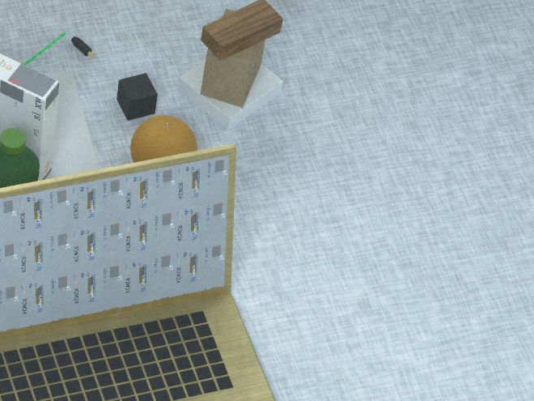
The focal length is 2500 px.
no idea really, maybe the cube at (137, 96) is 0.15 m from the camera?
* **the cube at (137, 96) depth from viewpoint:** 3.13 m
